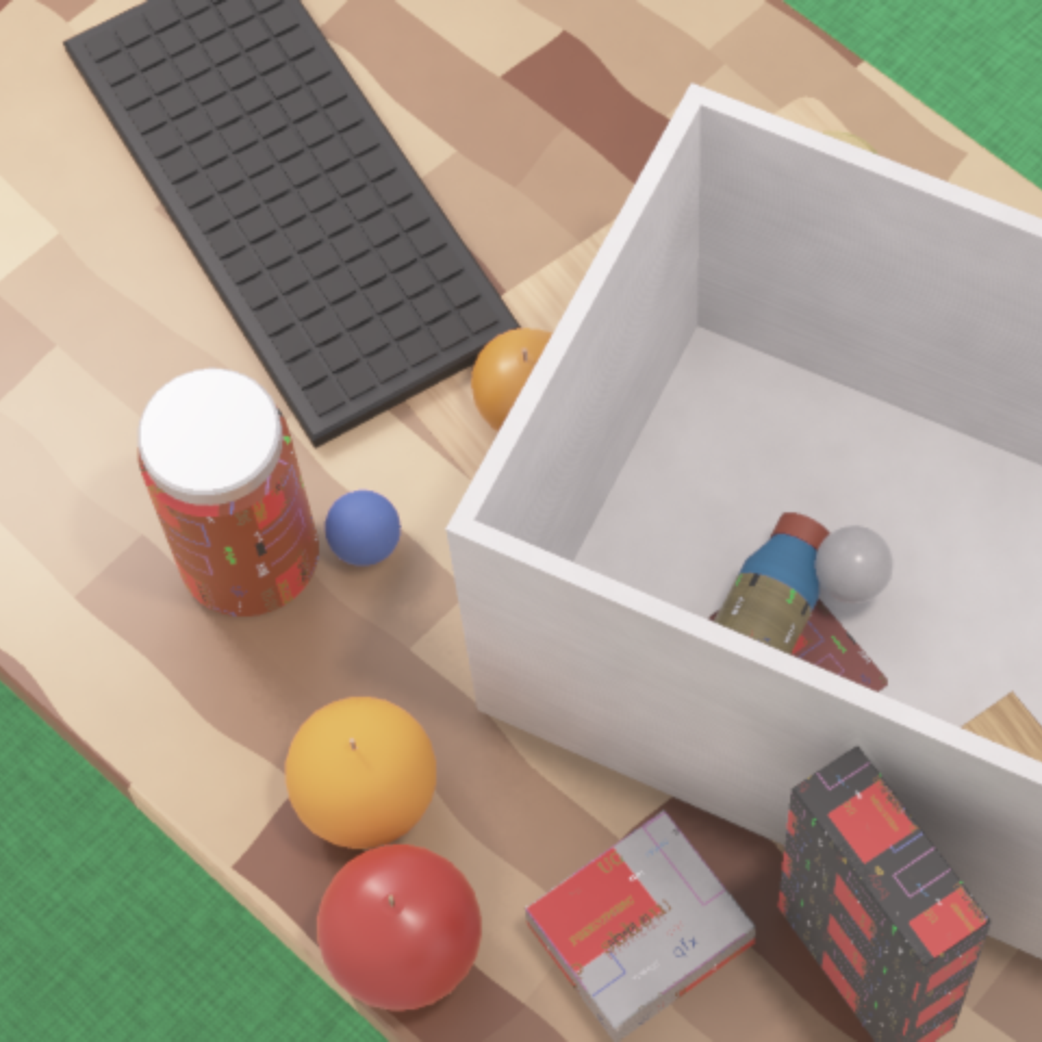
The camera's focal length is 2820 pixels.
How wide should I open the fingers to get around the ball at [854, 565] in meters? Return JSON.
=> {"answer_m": 0.04}
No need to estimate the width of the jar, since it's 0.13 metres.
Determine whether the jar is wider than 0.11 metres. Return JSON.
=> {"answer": true}
